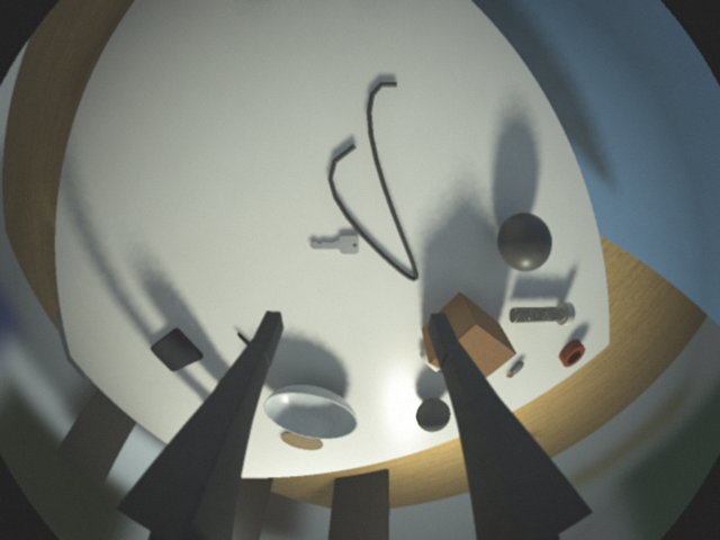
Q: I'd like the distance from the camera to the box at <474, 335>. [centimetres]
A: 22 centimetres.
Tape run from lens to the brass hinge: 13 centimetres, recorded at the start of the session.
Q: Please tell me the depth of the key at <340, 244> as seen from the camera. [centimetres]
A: 24.3 centimetres.
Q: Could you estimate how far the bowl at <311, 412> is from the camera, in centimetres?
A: 38.5 centimetres.
